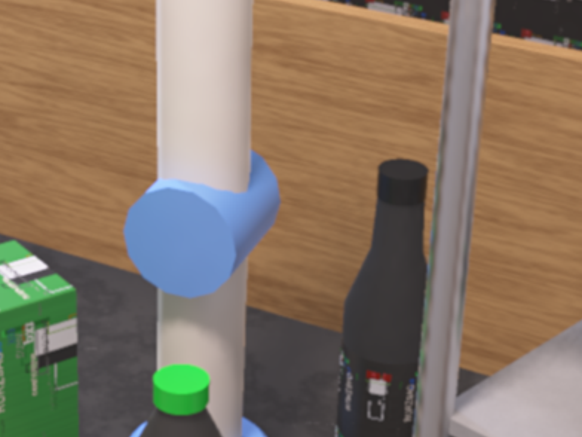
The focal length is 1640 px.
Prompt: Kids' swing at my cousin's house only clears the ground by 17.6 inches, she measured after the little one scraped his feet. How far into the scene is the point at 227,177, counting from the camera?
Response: Roughly 37.1 inches.

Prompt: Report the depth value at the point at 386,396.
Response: Roughly 39.6 inches.

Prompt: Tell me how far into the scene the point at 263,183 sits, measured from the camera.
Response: Roughly 38.6 inches.

